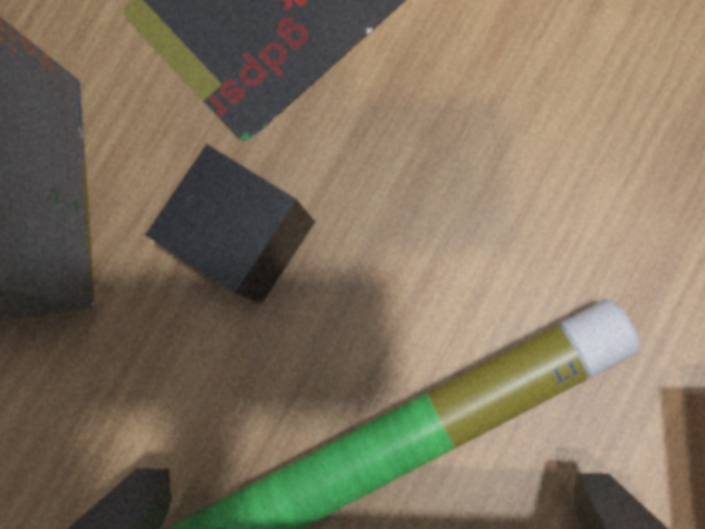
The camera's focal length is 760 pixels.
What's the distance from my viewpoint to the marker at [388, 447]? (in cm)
Around 17.2 cm.

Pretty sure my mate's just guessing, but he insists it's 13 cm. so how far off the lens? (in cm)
Estimated at 17.2 cm.

